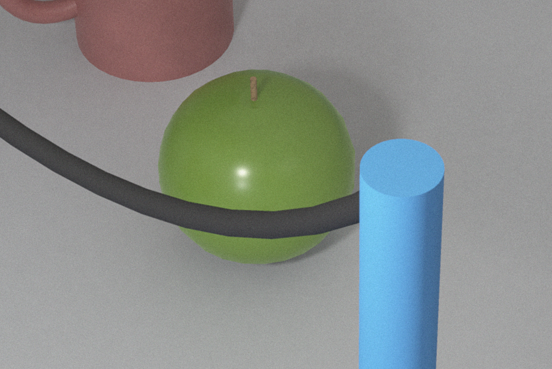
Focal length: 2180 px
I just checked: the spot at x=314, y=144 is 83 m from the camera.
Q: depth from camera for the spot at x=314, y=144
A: That 83 m doesn't fit this picture. I'd estimate 82.6 cm.
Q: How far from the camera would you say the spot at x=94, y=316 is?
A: about 84.9 cm
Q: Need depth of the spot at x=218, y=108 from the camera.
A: about 83 cm
